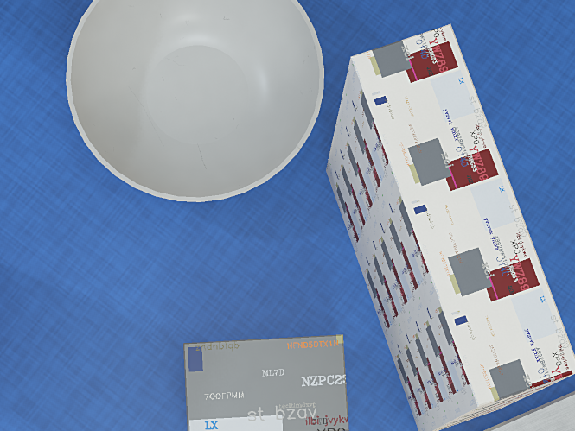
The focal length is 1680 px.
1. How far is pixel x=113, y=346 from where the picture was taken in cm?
107.6
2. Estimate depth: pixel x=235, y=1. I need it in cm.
109.6
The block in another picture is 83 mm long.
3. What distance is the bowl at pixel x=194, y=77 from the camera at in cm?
110.6
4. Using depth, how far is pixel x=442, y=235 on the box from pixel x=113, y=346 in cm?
32.7
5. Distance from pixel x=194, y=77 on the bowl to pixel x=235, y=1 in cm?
5.7
